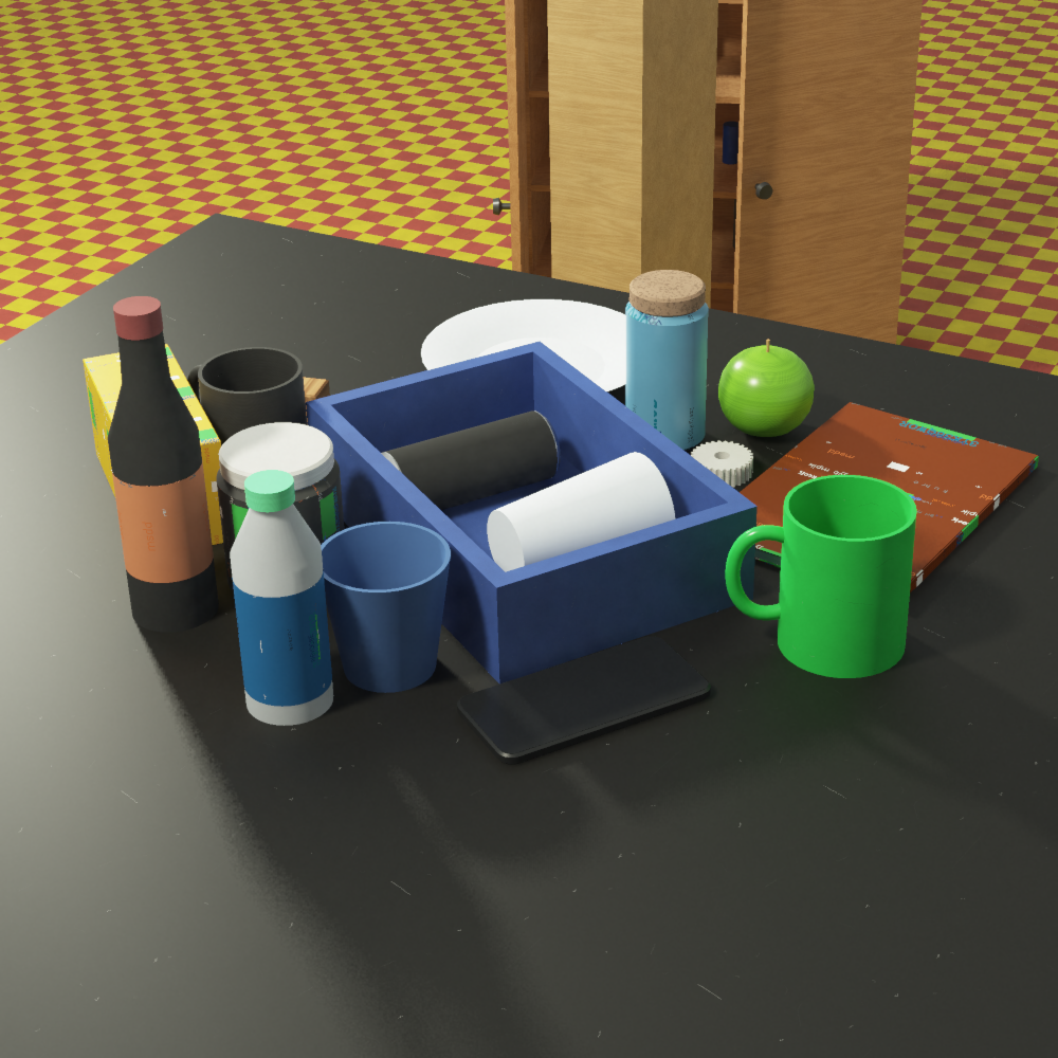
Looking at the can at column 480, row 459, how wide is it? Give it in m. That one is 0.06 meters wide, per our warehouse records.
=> 0.06 meters
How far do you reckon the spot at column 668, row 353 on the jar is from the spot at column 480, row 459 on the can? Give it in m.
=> 0.19 meters
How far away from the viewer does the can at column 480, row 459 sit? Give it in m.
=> 1.79 meters
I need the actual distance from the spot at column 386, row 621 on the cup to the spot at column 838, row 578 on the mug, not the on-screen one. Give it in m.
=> 0.34 meters
